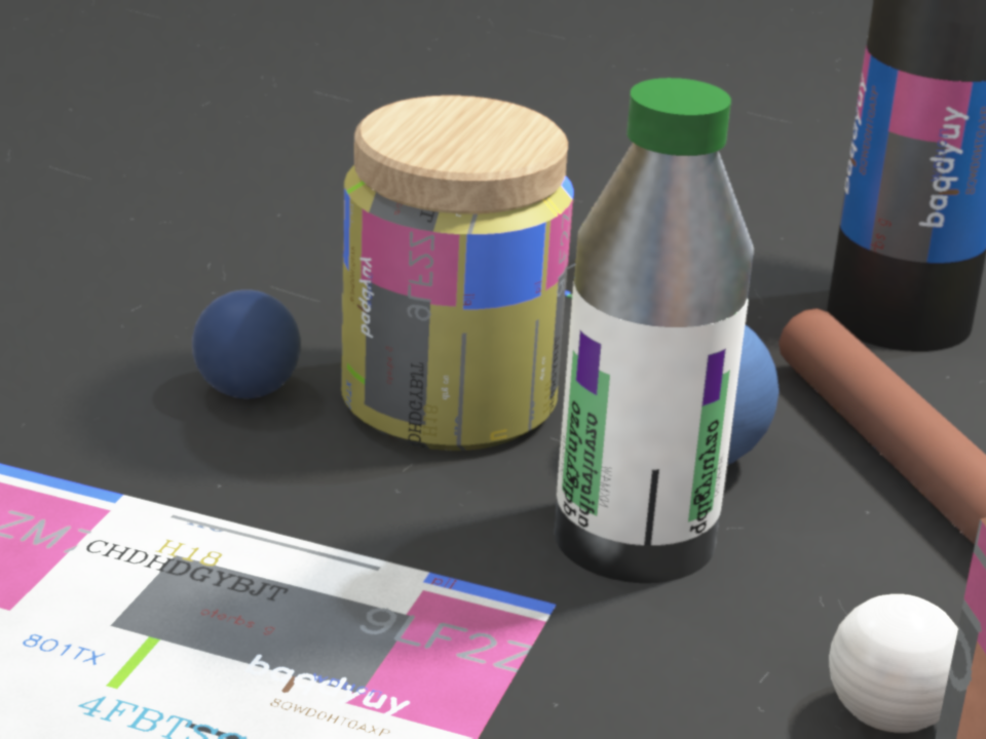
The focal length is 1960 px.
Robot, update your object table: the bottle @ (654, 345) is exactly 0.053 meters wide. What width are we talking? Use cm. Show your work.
Actual size ≈ 5.3 cm (your figure)
Answer: 5.3 cm
